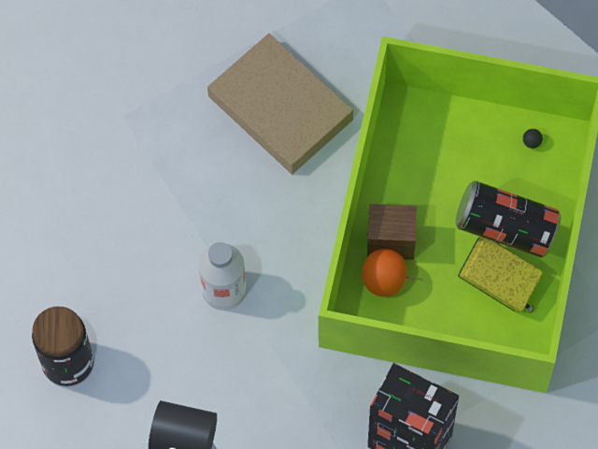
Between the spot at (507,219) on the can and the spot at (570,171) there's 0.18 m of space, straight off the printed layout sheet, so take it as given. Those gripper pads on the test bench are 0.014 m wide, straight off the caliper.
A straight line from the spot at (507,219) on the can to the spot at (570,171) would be 0.18 m long.
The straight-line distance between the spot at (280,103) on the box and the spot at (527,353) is 0.45 m.
